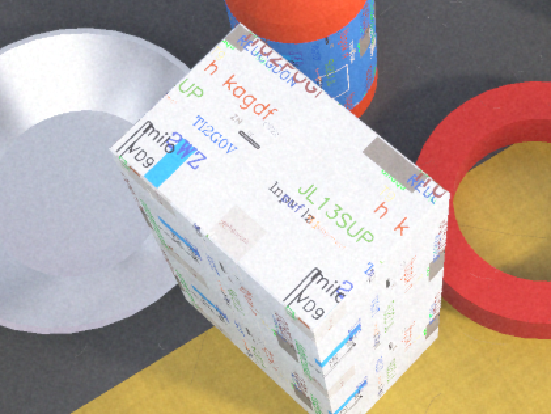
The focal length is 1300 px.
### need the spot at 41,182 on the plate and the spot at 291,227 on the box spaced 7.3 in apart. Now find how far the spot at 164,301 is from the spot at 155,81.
4.1 in

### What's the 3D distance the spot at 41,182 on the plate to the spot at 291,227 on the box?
9 in

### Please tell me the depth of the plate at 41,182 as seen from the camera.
24.2 in

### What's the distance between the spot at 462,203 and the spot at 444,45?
3.2 in

